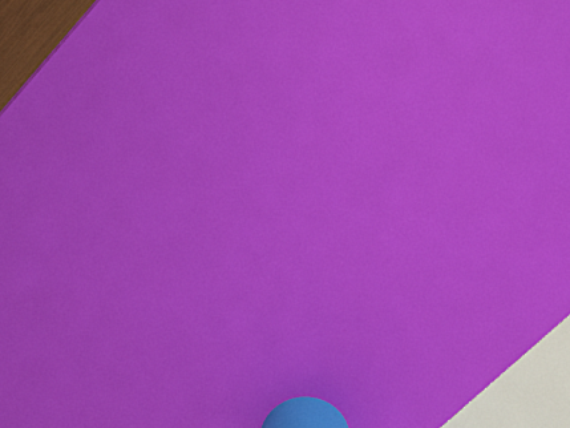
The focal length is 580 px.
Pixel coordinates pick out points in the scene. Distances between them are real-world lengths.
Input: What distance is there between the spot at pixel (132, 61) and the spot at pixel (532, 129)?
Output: 15.6 centimetres
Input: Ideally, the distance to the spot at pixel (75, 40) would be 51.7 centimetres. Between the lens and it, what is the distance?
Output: 22.9 centimetres
